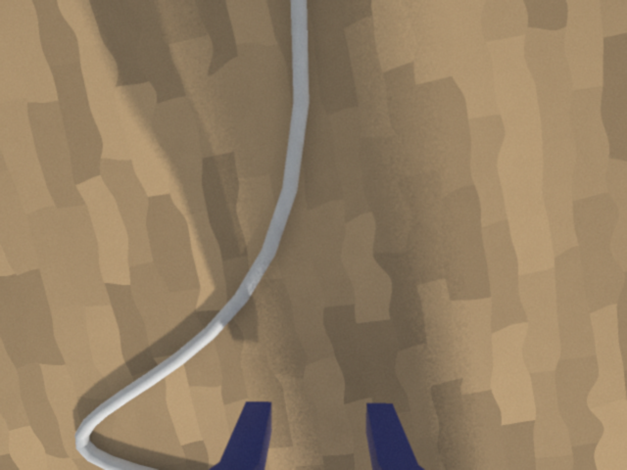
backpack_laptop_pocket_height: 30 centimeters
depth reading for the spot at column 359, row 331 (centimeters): 15
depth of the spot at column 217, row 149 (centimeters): 14
